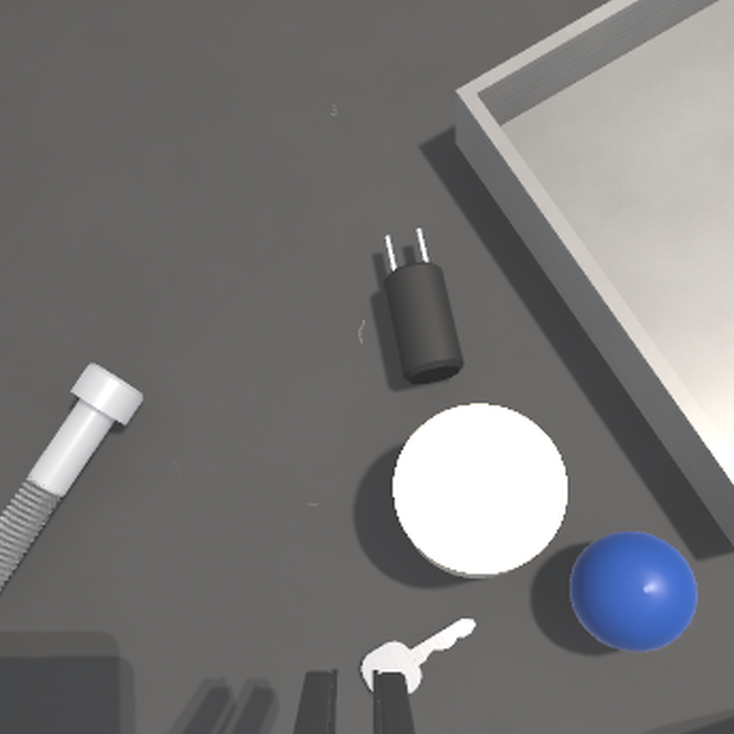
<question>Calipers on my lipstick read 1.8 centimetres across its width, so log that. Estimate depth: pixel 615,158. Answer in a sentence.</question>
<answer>Along the camera's viewing axis, pixel 615,158 is 30.9 centimetres out.</answer>
